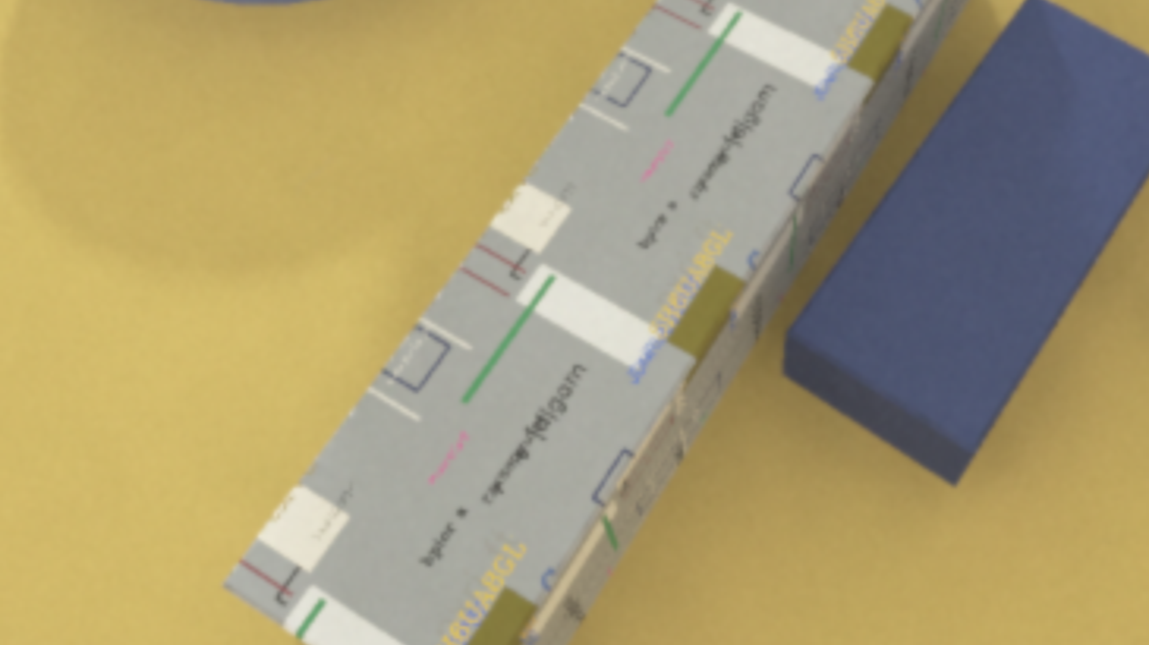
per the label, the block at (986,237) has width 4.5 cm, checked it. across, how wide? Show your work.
Physical size ~ 4.5 cm (as stated)
There's nothing to calculate: the width is 4.5 cm.
